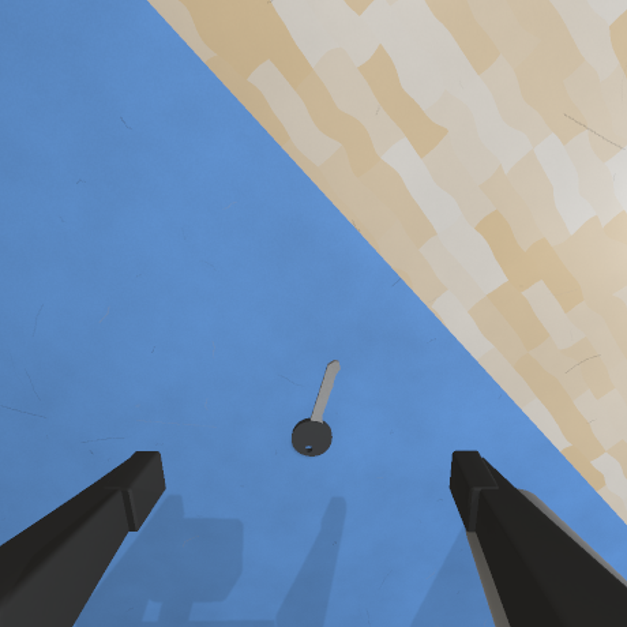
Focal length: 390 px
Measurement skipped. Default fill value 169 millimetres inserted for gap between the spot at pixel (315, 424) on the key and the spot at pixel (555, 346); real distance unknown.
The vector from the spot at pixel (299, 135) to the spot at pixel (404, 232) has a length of 60 millimetres.
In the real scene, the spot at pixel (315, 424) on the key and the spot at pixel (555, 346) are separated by 128 millimetres, point to point.
